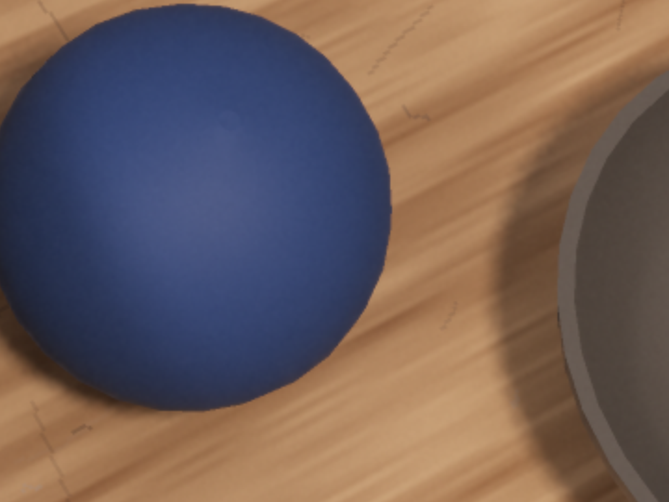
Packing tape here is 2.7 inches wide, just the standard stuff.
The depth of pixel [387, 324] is 19.7 inches.
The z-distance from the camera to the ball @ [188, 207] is 16.9 inches.
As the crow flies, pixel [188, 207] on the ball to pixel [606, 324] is 3.9 inches.
